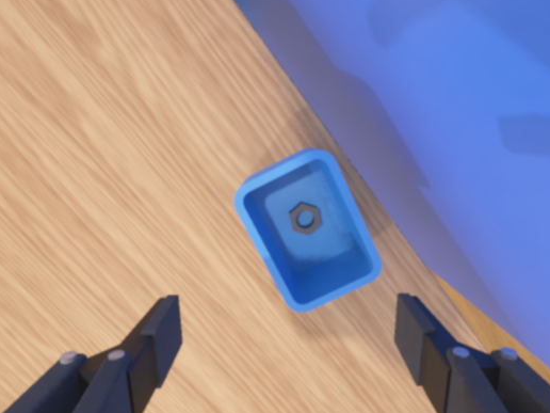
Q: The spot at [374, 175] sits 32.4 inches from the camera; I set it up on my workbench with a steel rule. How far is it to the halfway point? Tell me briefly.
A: That would be 16.2 inches.
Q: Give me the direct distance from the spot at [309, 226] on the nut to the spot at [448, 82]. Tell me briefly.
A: 9.7 inches
